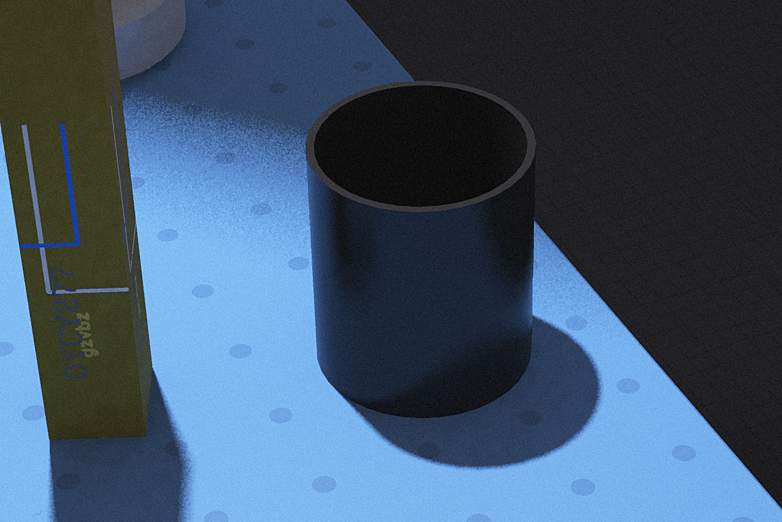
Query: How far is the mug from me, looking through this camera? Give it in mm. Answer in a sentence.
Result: In camera coordinates, the mug has a depth of 782 mm.
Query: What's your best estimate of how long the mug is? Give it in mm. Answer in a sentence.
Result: Along its longest axis, the mug measures 125 mm.
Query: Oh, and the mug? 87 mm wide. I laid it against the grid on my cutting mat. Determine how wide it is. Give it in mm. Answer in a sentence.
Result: The span of the mug from edge to edge is 87 mm.
